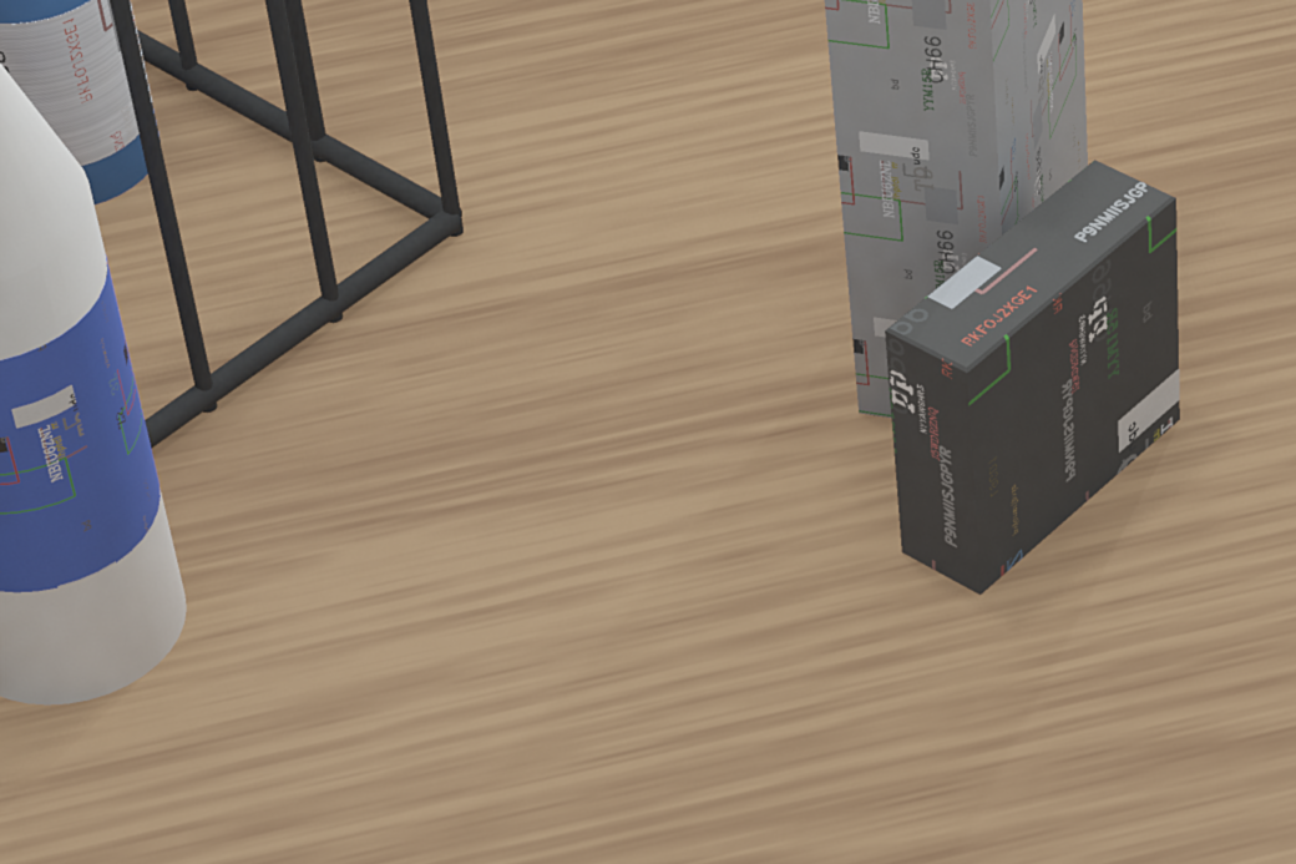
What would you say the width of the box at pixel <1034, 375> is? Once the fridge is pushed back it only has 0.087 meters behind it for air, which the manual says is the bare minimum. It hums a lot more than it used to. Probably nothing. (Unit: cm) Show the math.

Depth ≈ 111.3 cm
Opposite edges: (897, 494), (1177, 247)
Apparent size = √((1177 − 897)² + (494 − 247)²) = 373 px
Focal length ≈ 4340 px
Actual size = depth × apparent size / focal length = 111.3 × 373 / 4340 = 9.6 cm
